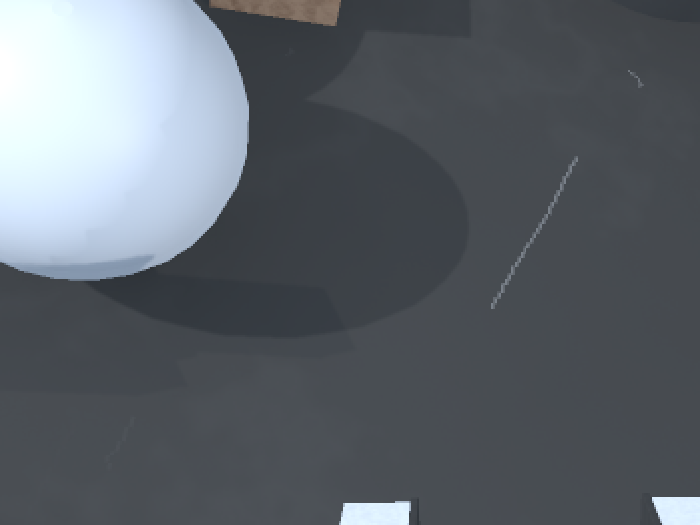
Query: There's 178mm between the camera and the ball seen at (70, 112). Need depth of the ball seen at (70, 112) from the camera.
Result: 178mm
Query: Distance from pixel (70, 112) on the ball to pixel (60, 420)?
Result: approx. 75mm
